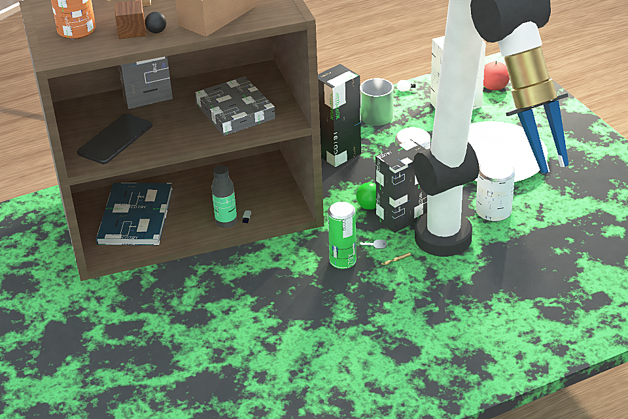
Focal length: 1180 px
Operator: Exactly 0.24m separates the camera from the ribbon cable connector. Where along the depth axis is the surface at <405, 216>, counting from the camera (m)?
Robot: 2.41m
